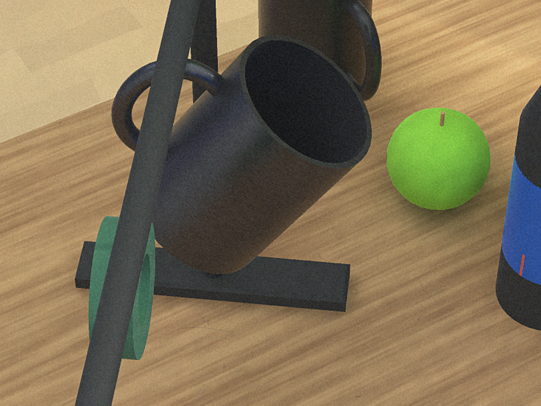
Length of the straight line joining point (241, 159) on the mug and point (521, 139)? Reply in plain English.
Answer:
Estimated: 19 centimeters.
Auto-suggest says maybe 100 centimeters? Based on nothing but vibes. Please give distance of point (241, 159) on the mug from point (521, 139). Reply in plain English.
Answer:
I get 19 centimeters.
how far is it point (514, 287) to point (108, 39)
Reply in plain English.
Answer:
143.4 centimeters or so.
